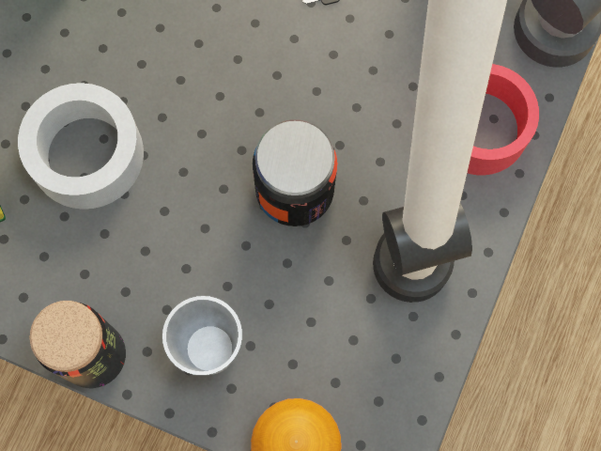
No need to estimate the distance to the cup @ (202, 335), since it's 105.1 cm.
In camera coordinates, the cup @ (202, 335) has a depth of 105.1 cm.
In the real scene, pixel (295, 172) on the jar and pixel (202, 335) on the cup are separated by 20 cm, point to point.
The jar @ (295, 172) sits 98.3 cm from the camera.
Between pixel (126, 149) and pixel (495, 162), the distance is 37.6 cm.
